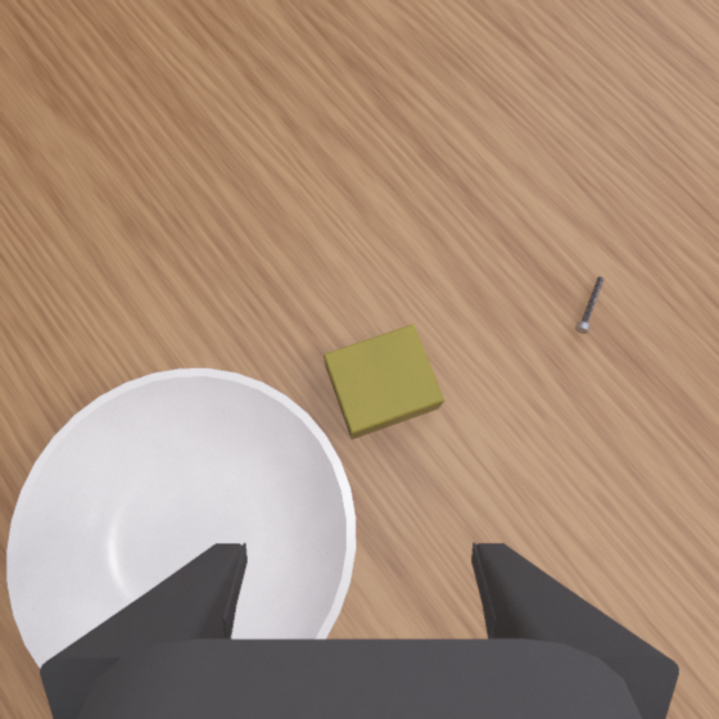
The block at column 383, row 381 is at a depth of 0.23 m.
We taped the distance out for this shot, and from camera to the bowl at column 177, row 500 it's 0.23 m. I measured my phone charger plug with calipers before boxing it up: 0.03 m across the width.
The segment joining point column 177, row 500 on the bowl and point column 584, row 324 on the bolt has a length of 0.19 m.
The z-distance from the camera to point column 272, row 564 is 0.22 m.
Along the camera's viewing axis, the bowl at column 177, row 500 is 0.23 m out.
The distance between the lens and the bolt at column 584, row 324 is 0.25 m.
